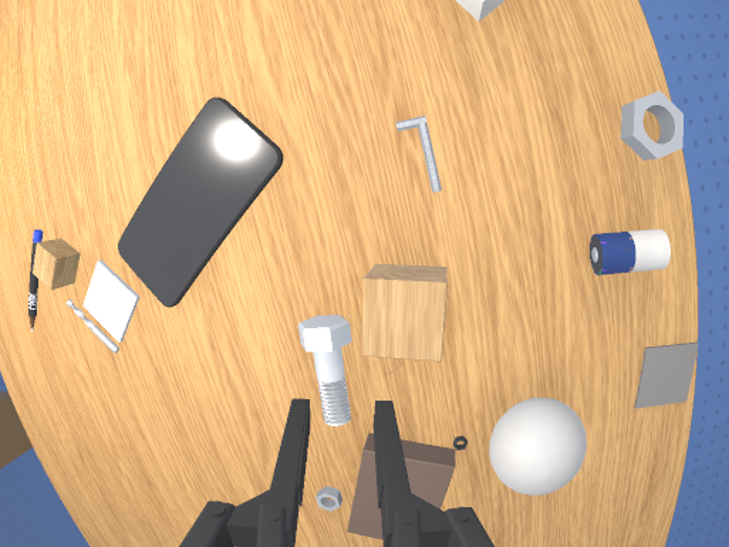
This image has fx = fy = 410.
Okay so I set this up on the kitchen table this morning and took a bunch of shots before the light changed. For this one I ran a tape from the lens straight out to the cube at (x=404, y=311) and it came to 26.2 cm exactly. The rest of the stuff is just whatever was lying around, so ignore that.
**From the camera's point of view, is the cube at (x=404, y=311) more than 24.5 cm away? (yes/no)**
yes

